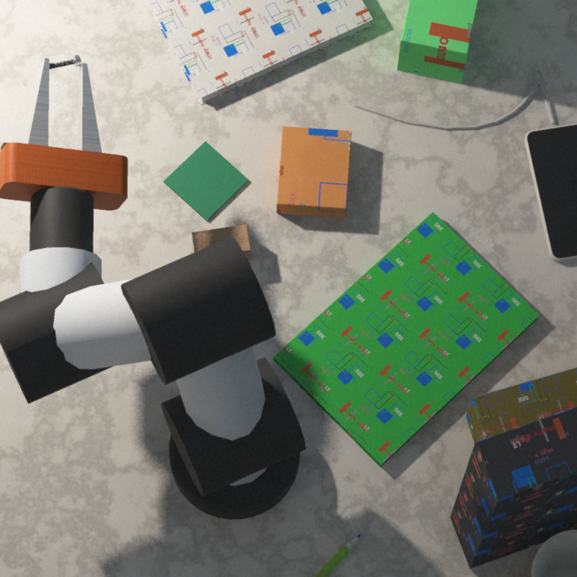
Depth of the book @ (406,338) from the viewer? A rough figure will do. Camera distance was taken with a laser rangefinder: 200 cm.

200 cm

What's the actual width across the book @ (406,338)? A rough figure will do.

13 cm

